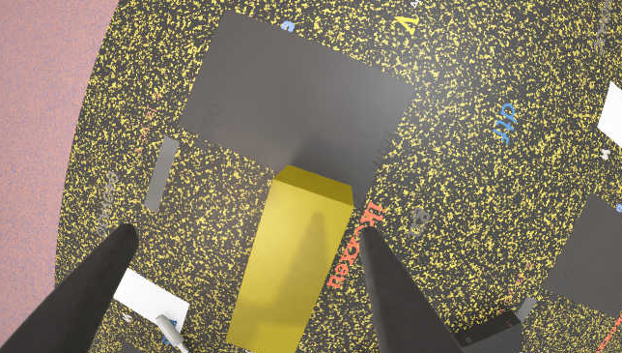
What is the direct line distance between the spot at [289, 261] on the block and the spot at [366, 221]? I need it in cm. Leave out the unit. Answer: 7.3
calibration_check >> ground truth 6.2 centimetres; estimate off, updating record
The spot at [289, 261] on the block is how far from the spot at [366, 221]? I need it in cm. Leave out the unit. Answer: 6.2
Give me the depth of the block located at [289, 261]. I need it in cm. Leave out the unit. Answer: 16
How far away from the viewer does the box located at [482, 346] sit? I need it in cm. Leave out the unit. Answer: 19
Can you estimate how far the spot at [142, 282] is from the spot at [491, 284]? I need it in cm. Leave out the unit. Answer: 25.7
